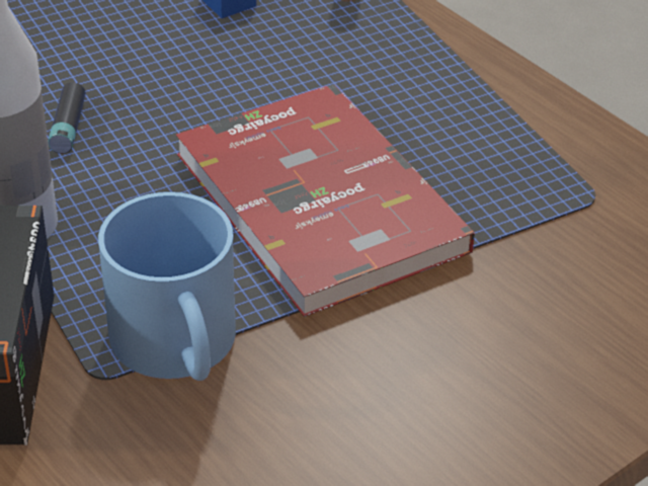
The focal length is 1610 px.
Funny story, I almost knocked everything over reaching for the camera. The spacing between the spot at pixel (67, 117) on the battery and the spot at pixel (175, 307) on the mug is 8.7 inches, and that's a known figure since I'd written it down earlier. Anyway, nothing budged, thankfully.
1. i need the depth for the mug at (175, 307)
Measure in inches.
31.9 inches
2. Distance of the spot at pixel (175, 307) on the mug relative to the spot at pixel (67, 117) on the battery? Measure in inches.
8.7 inches
